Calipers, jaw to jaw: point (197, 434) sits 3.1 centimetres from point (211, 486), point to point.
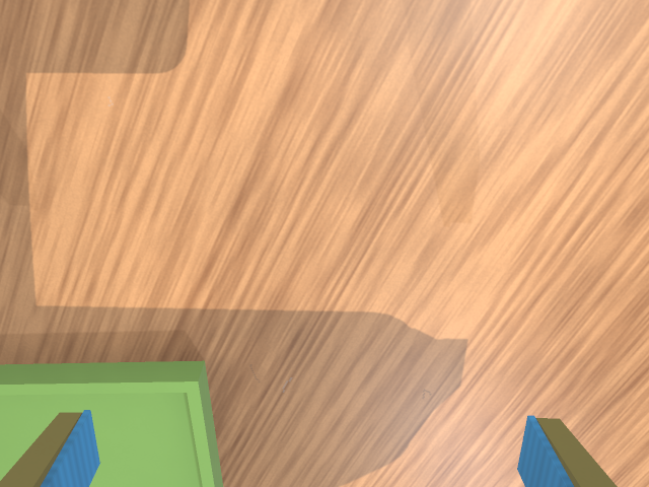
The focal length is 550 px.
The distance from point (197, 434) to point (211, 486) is 3.1 centimetres.
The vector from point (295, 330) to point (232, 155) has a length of 7.9 centimetres.
